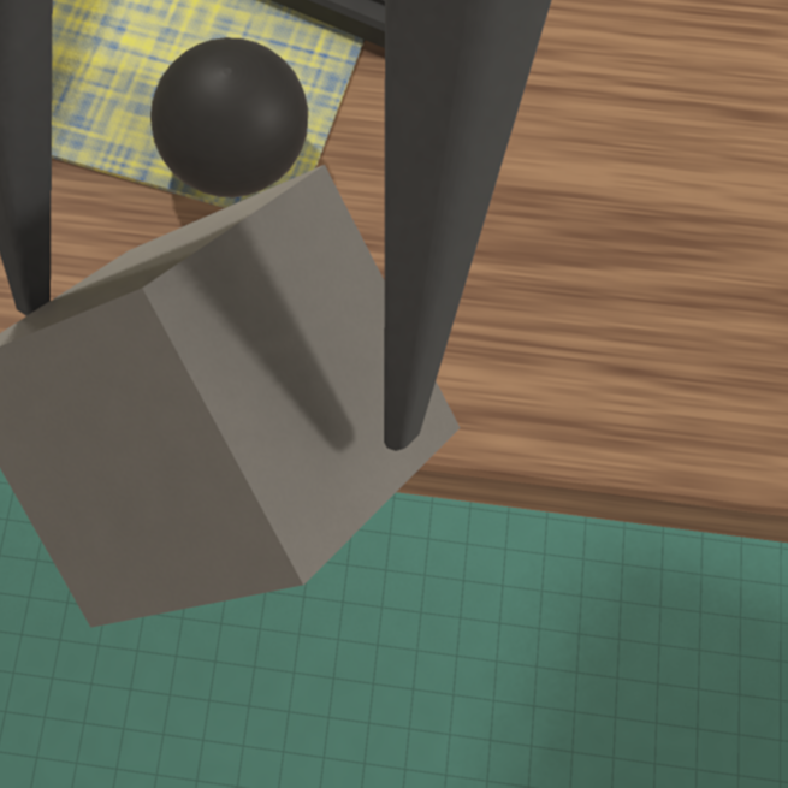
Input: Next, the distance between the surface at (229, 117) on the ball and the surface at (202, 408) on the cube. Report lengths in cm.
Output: 33.7
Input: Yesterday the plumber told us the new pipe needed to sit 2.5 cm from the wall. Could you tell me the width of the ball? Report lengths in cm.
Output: 5.5
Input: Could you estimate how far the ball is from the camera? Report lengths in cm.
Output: 56.5
